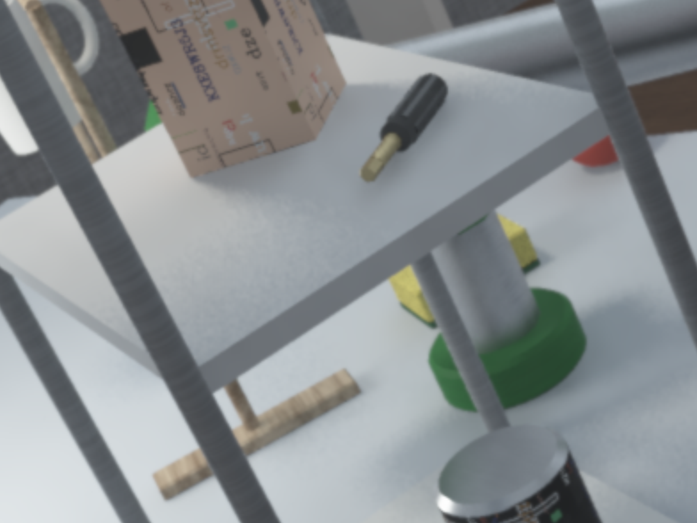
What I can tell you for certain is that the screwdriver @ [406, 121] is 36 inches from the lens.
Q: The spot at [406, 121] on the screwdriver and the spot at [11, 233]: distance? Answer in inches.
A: 10.1 inches
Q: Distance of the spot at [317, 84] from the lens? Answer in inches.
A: 39.5 inches
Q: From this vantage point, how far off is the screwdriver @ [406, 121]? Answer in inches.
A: 36 inches
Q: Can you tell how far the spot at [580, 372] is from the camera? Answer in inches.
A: 51.3 inches
